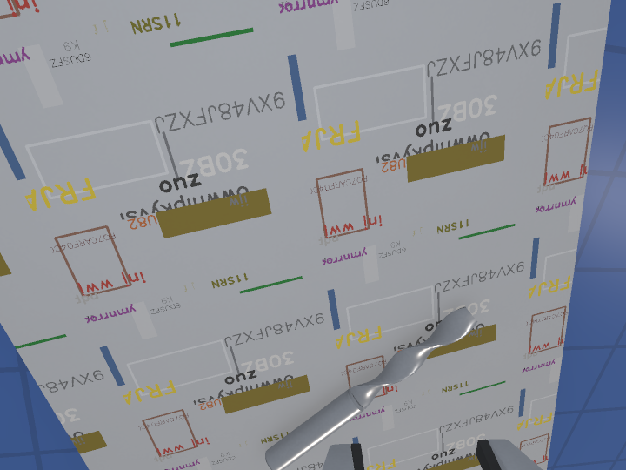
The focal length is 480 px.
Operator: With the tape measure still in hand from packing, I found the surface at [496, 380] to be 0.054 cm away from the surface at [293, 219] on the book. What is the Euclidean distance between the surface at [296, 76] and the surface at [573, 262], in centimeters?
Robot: 10 cm
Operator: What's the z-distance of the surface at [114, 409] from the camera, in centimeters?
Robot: 13.2 cm
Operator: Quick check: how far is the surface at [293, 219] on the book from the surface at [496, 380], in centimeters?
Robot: 0.054 cm can't be right. It looks like about 9.5 cm.
